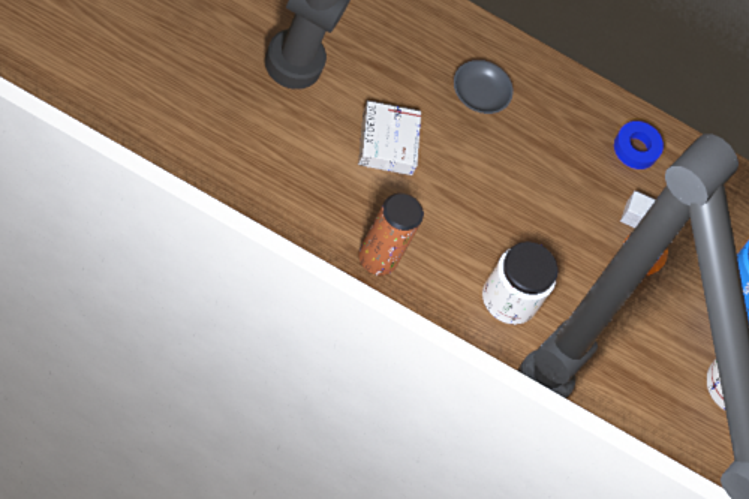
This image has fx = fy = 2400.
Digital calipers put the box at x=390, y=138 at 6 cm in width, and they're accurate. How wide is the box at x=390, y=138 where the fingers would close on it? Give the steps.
Physical size = 6.0 cm (from the question)
So the width is 6.0 cm.
